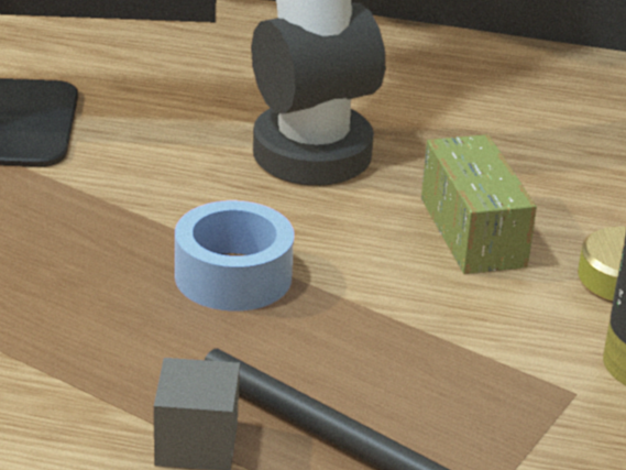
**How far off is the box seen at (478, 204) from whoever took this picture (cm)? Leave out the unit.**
149

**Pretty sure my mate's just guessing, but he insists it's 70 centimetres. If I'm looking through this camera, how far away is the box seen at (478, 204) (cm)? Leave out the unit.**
149

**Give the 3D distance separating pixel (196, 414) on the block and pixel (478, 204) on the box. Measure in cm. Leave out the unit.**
38

